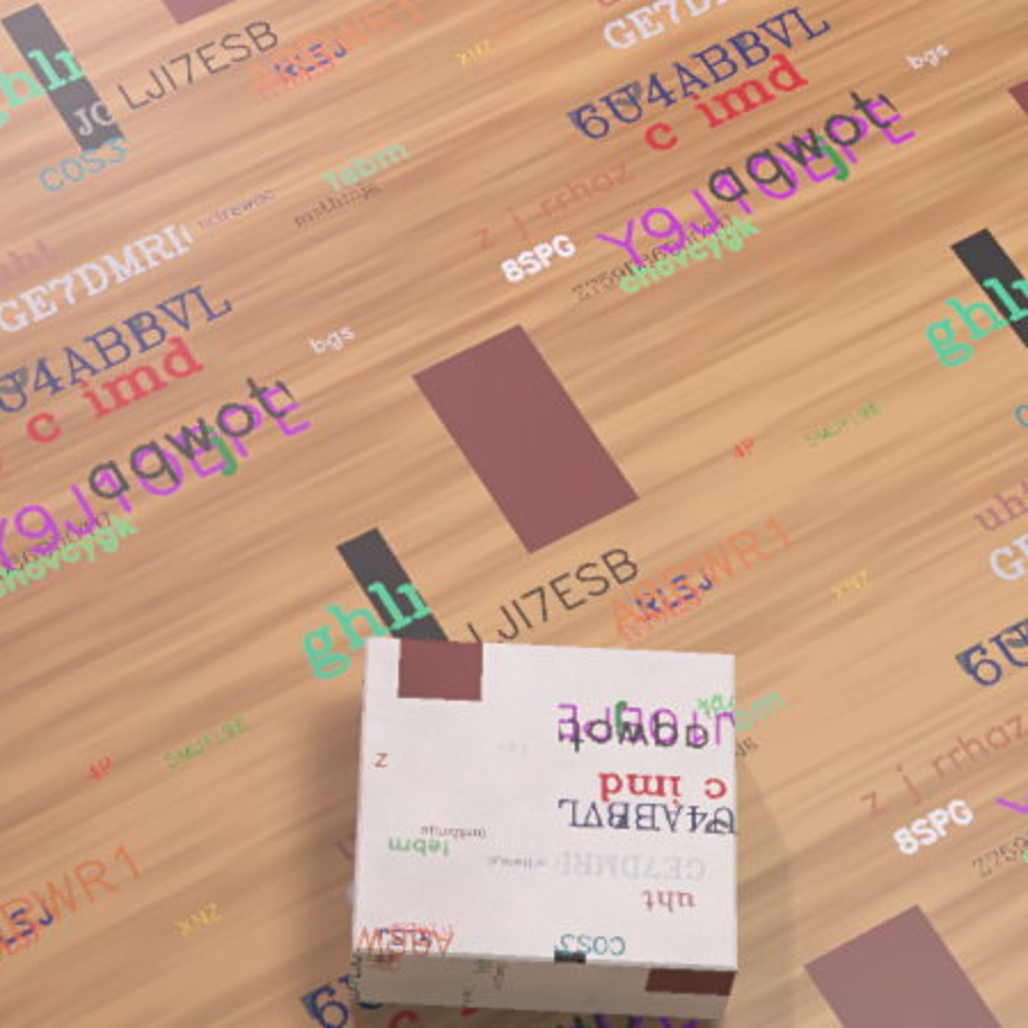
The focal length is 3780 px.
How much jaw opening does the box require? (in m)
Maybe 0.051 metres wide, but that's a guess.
0.079 metres
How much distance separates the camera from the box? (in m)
0.8 metres
